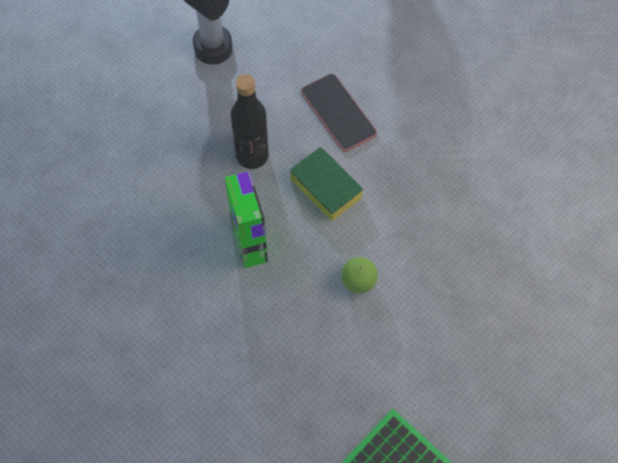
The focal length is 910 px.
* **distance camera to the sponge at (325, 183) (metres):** 1.59
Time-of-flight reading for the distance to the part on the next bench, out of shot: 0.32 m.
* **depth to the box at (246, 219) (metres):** 1.4
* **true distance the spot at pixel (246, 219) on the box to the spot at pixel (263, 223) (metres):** 0.03
